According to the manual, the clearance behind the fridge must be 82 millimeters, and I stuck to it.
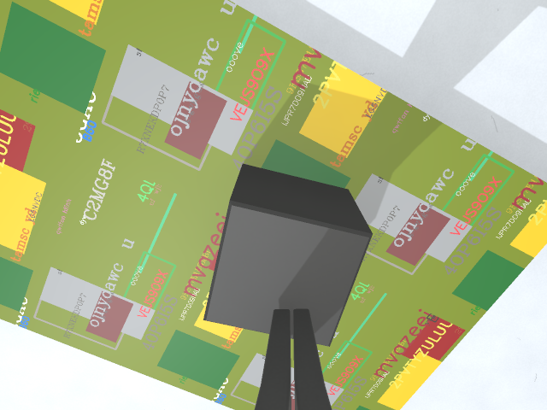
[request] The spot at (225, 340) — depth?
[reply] The depth is 177 millimeters.
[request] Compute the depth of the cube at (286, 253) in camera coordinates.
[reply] Close to 111 millimeters.
